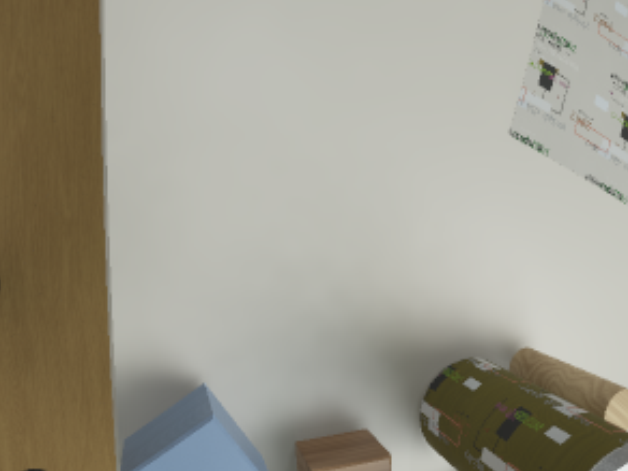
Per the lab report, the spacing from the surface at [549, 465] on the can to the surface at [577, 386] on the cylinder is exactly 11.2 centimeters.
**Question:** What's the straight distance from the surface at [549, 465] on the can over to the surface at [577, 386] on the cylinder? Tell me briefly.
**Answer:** 11.2 centimeters, as you mentioned.

